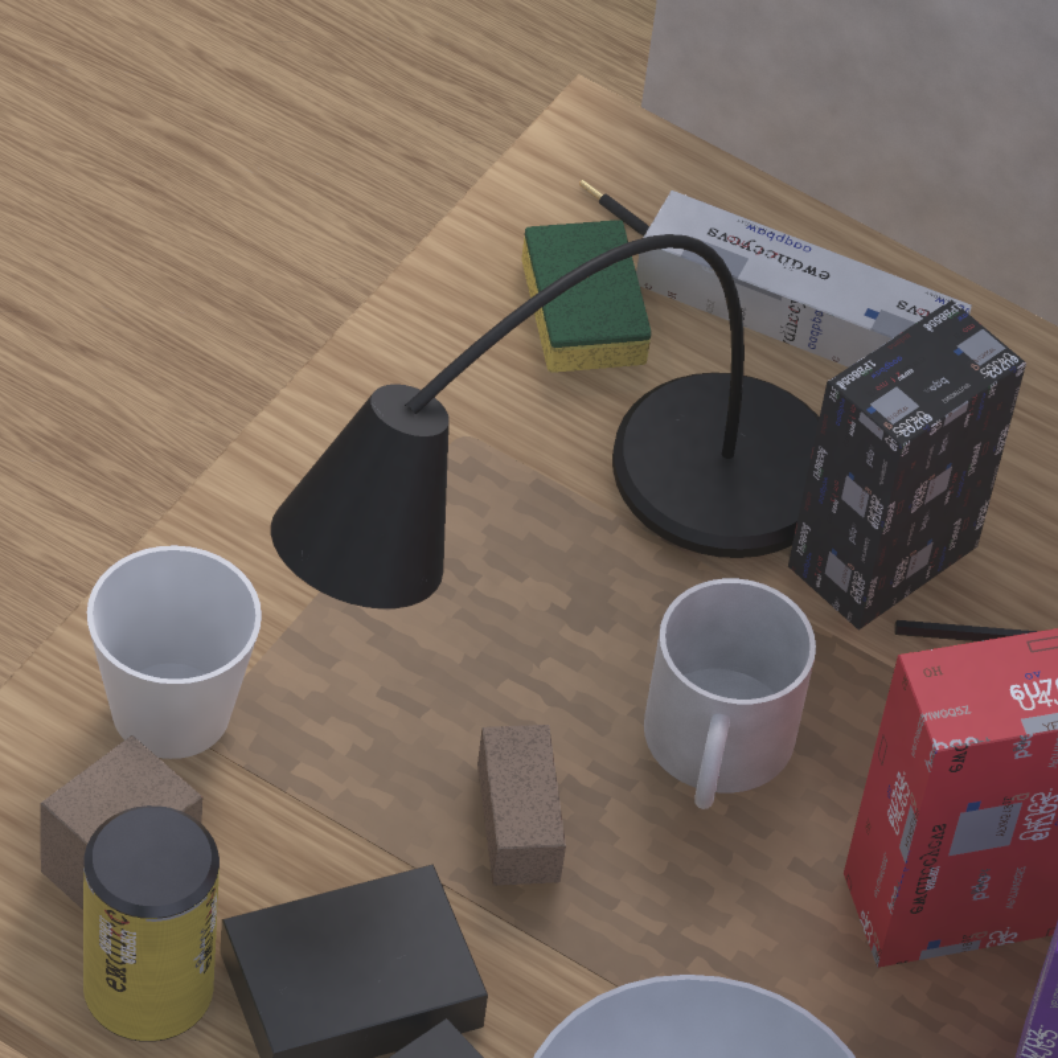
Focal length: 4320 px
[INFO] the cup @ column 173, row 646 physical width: 0.09 m
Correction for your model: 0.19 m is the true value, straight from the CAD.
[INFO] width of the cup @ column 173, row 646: 0.19 m
